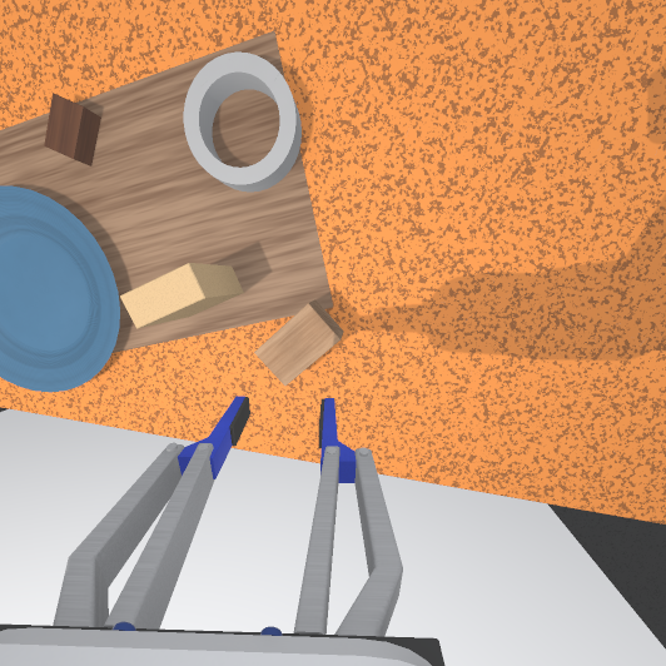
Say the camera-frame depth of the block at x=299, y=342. Close to 27.5 centimetres.
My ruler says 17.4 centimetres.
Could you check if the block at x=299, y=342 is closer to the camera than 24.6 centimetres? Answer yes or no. yes
